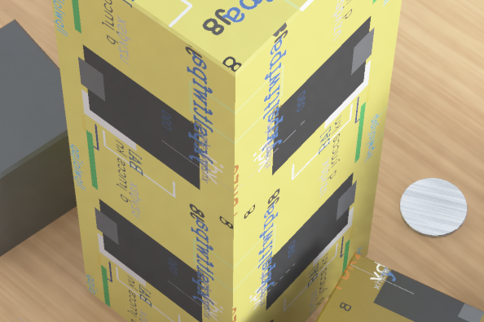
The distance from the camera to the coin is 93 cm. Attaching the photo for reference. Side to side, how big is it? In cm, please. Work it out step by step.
Distance = 93.0 cm (from the question)
Endpoints: (399, 208), (467, 208)
Size in pixels = 467 − 399 = 68 px
Focal length ≈ 1960 px
Actual size = distance × size in pixels ÷ focal length = 93.0 × 68 ÷ 1960 = 3.2 cm
